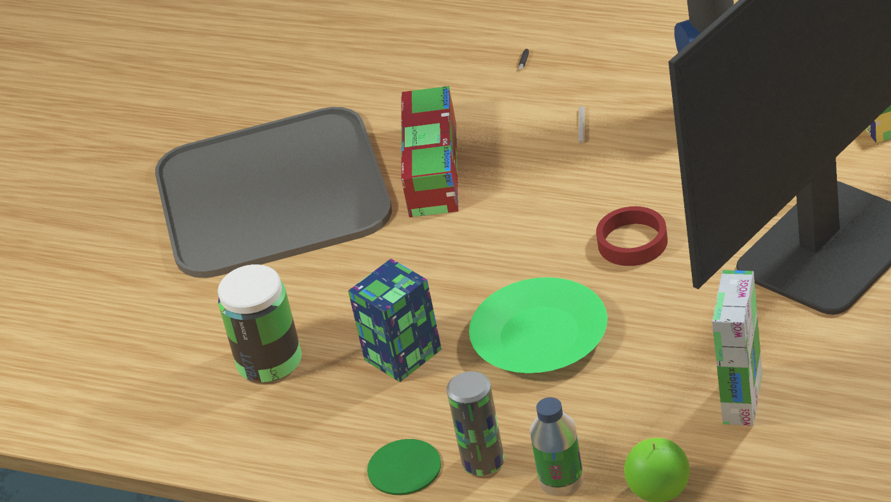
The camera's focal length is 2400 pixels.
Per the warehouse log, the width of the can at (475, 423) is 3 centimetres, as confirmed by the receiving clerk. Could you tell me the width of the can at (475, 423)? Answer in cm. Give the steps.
Physical size ~ 3.0 cm (from the question)
There's nothing to calculate: the width is 3.0 cm.
